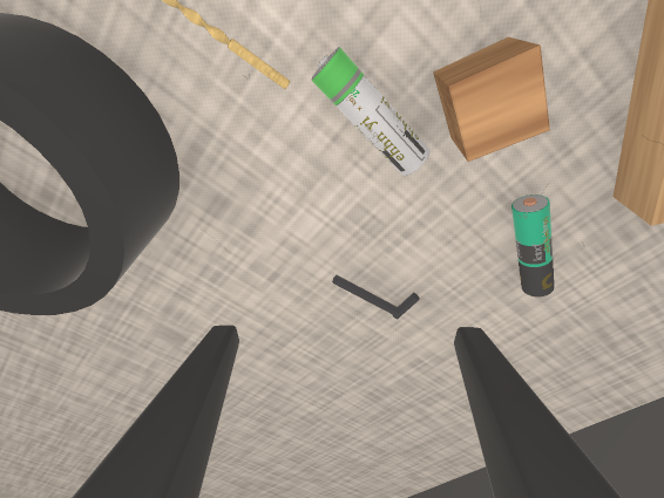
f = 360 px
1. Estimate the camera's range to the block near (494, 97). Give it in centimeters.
Roughly 10.9 centimeters.
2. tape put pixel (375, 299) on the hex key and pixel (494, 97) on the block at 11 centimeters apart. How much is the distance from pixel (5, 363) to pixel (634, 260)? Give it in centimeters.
It comes to 37.6 centimeters.
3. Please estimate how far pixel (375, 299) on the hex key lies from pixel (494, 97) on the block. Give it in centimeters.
From what you told me, 11 centimeters.
